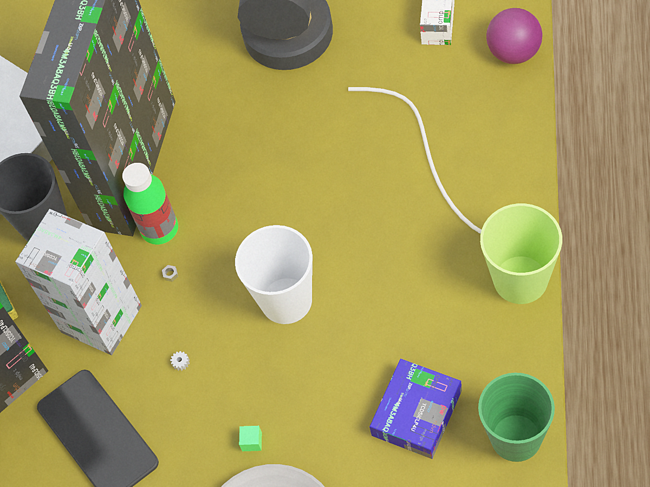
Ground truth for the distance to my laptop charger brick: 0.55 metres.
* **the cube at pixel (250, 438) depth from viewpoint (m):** 1.61
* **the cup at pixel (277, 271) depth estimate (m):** 1.7
